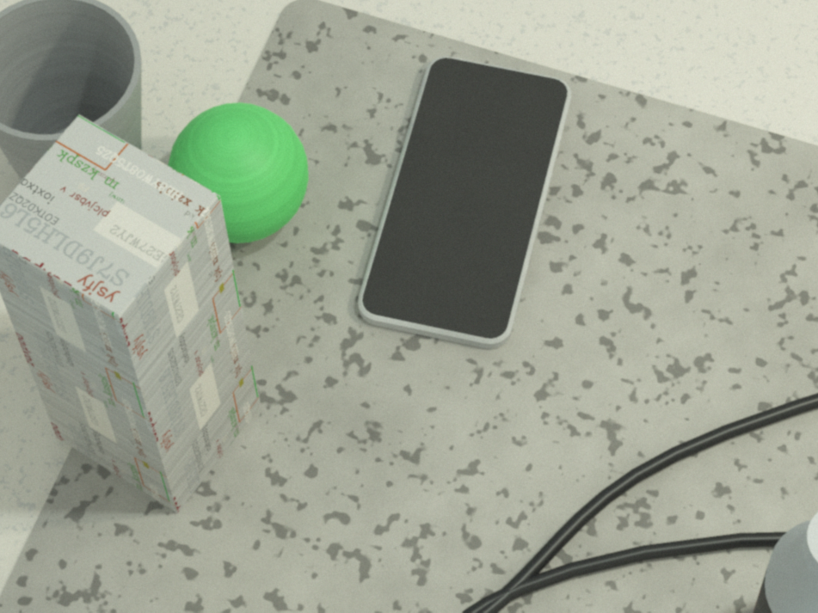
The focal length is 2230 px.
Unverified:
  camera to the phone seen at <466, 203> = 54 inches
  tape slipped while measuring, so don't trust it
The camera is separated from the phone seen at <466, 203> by 42.7 inches.
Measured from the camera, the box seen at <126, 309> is 33.4 inches away.
